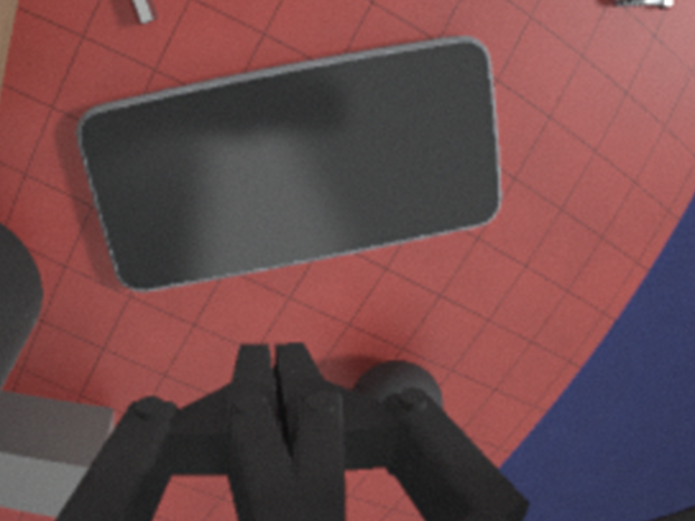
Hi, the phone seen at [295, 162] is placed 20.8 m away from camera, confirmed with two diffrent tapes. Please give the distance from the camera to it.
It looks closer to 20.8 centimeters, so I'd double-check that 20.8 m.

